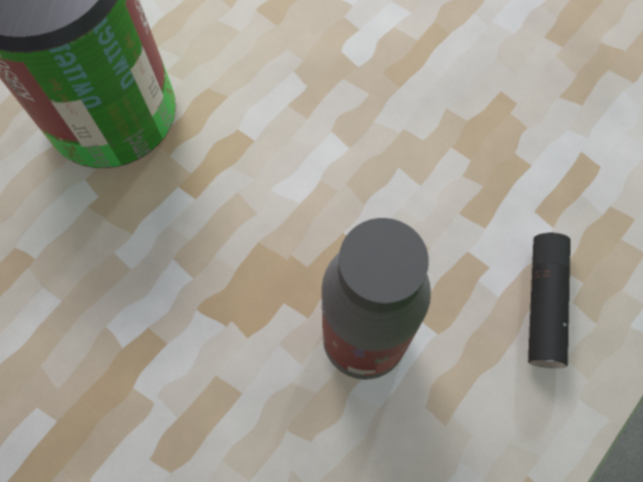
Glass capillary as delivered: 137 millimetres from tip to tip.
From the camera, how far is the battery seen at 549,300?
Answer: 317 millimetres.
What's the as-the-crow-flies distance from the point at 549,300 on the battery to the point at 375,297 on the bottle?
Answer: 138 millimetres.
